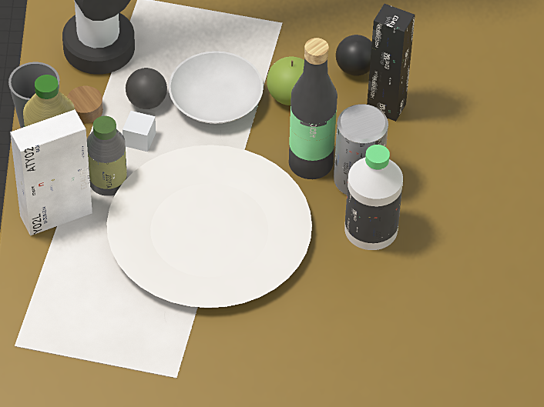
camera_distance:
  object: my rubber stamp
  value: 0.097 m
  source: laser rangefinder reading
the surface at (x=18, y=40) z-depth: 4.32 m.
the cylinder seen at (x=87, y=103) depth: 3.01 m.
